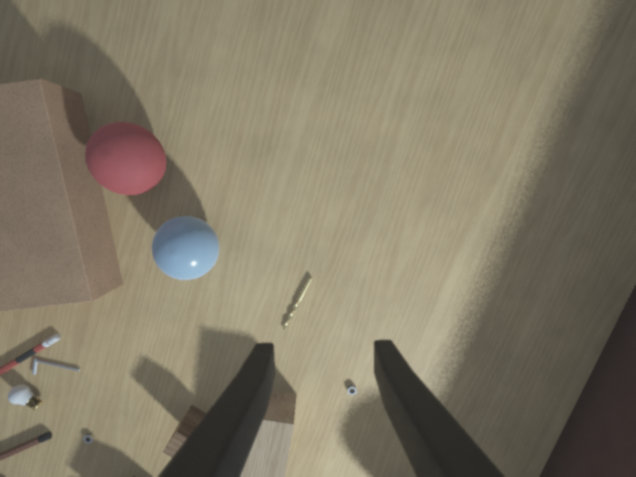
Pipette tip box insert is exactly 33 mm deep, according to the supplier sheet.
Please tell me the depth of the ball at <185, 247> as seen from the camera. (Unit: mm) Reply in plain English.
The camera depth at the ball at <185, 247> is 323 mm.
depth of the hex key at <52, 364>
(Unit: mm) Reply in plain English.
Measured from the camera, the hex key at <52, 364> is 402 mm away.
